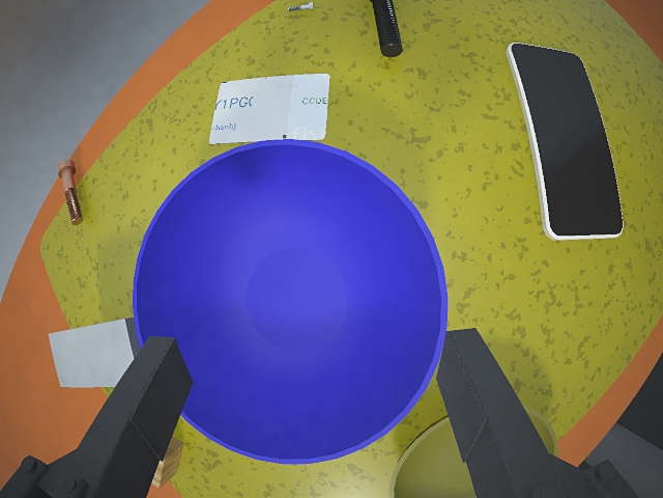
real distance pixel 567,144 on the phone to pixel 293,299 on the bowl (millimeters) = 215
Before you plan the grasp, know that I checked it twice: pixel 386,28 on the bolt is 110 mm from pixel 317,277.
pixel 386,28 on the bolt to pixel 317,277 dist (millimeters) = 110
